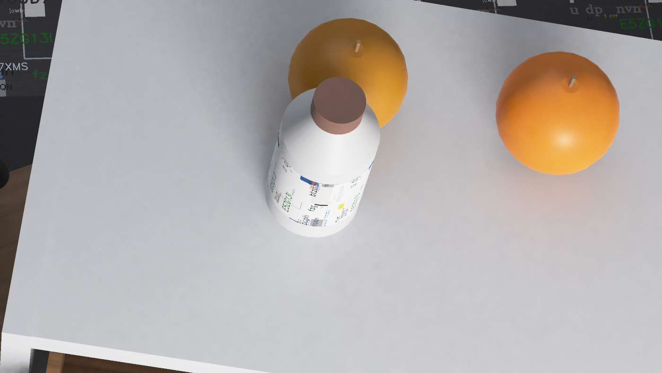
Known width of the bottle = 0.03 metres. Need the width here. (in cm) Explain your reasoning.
True span ≈ 3.0 cm (as stated)
There's nothing to calculate: the width is 3.0 cm.
